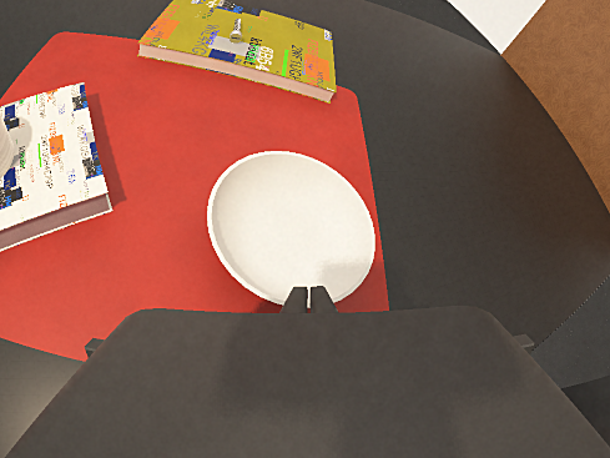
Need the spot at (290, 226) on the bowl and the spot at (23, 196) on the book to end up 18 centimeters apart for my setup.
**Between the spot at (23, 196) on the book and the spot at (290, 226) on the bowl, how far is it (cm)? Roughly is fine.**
21

